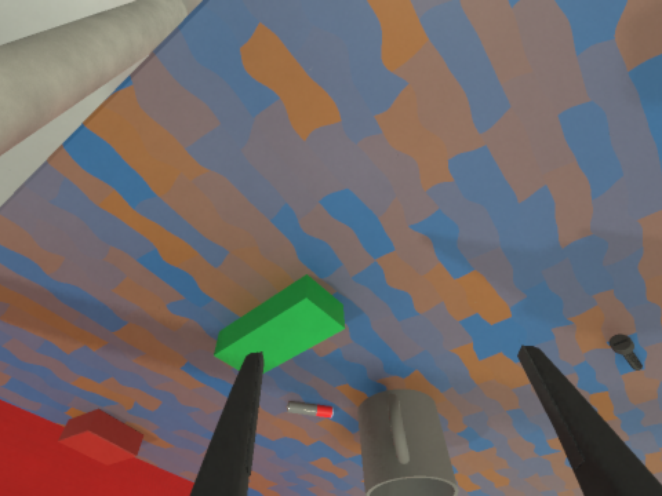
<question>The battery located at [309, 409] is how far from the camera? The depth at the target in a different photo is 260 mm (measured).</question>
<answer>about 368 mm</answer>
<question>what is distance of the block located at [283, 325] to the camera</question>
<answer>about 269 mm</answer>
